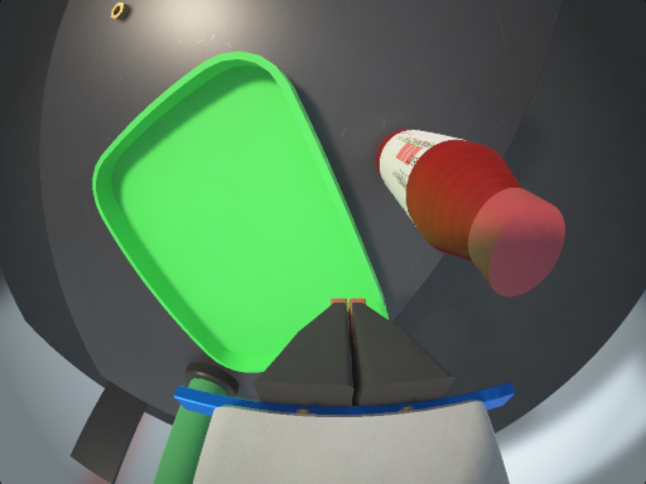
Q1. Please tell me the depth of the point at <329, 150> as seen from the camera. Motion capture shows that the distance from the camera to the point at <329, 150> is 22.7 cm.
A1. It's 22.7 cm.

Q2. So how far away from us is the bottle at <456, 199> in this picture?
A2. 9.5 cm from the camera.

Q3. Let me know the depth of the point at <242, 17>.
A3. The depth is 16.2 cm.

